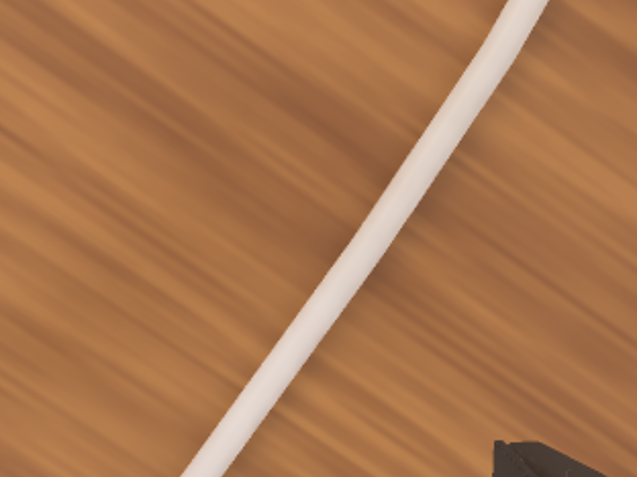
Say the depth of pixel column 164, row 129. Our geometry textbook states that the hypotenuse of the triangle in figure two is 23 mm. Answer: 164 mm
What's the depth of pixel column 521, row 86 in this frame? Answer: 172 mm
